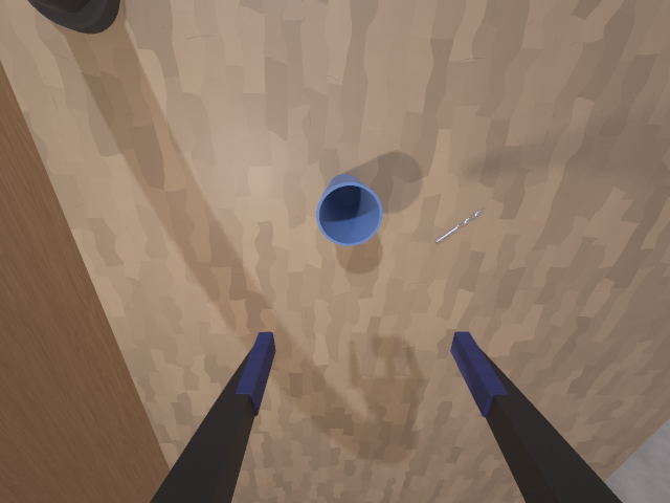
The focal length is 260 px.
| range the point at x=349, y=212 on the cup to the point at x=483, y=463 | 78.4 cm. |
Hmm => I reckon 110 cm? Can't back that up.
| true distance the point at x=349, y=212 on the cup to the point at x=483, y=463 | 78.4 cm. |
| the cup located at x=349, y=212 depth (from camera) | 34.8 cm. |
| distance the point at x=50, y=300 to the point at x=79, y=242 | 142.3 cm. |
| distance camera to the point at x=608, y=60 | 29.7 cm. |
